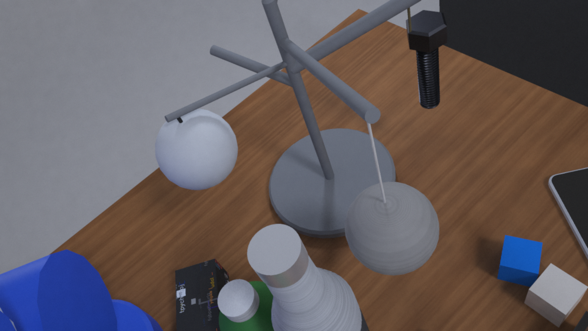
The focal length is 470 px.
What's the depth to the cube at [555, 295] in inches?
15.2 inches

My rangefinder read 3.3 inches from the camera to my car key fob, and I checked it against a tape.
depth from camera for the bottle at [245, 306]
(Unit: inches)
14.1 inches

